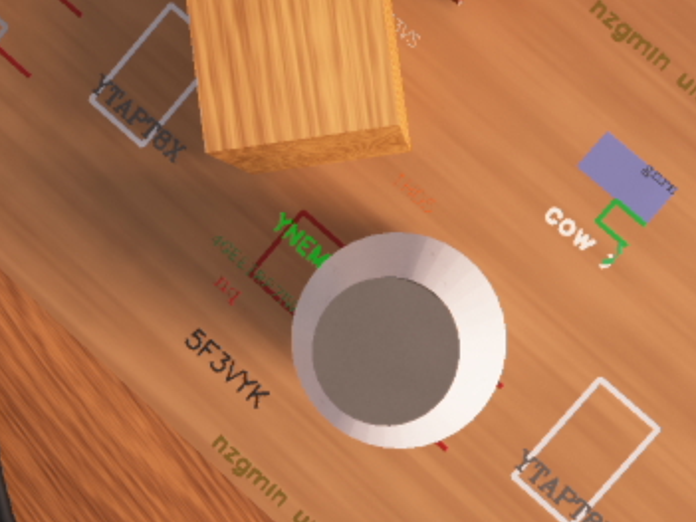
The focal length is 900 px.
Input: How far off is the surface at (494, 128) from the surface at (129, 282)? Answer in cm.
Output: around 12.8 centimeters
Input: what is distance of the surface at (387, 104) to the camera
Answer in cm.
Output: around 23.3 centimeters
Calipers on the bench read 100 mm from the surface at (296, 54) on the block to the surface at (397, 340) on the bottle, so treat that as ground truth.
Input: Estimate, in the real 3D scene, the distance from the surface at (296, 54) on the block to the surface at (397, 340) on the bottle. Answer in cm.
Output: 10 centimeters
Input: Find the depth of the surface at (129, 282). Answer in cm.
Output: around 31.7 centimeters
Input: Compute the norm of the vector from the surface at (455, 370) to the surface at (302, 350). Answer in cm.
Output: around 4.7 centimeters
